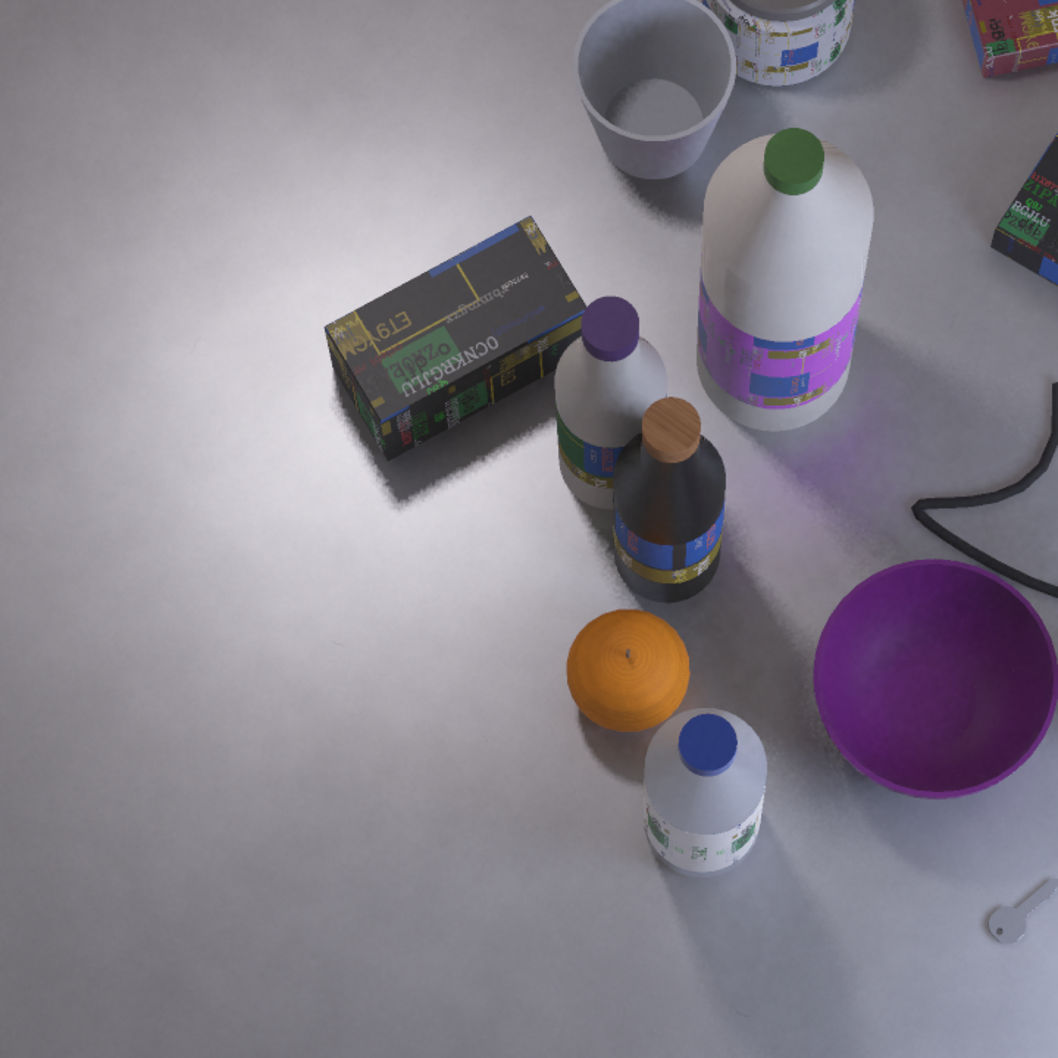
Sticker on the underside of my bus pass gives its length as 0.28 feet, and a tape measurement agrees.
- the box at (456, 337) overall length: 0.5 feet
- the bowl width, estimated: 0.4 feet
